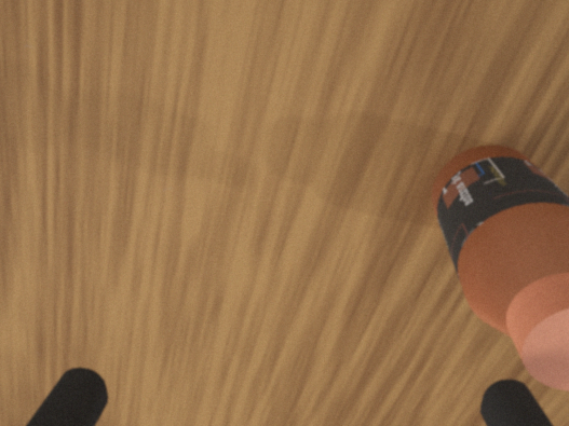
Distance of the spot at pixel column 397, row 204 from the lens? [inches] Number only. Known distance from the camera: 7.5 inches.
7.5
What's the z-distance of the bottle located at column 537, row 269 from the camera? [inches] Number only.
4.4
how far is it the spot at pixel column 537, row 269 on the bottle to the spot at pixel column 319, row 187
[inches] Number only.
3.9
